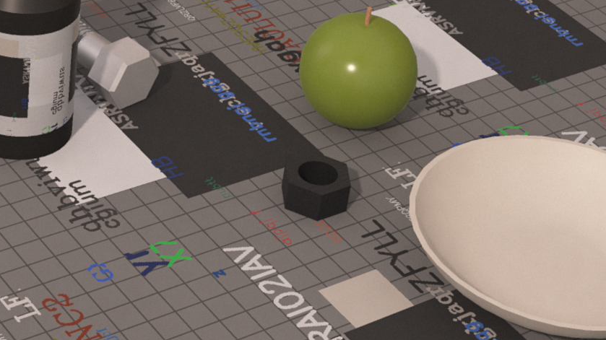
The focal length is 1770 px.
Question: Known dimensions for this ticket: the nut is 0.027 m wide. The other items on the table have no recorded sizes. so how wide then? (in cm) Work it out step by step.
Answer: True size = 2.7 cm (given)
Answer: 2.7 cm
